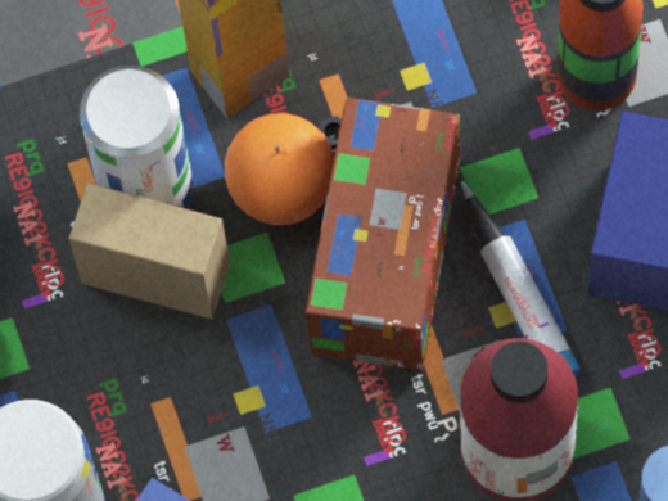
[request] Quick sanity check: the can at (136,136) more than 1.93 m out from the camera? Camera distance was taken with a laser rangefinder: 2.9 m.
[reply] yes
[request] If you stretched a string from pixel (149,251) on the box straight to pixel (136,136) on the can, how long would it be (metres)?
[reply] 0.09 m
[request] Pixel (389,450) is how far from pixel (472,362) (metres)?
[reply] 0.15 m
